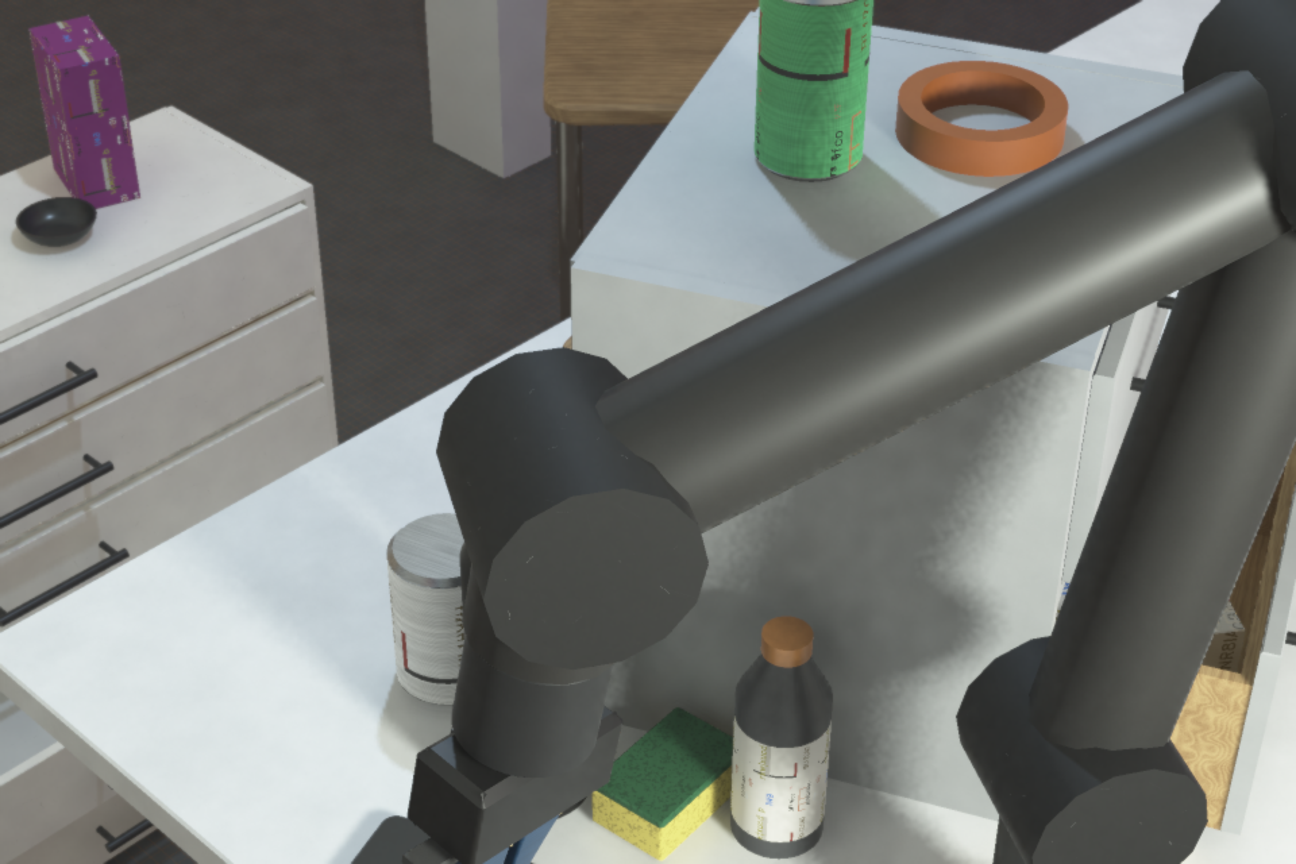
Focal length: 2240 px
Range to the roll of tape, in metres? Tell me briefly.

That's 1.34 metres.

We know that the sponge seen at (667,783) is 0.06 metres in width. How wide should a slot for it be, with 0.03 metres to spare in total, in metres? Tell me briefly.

That would be 0.09 metres.

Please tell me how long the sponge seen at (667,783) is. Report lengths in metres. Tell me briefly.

It's 0.09 metres long.

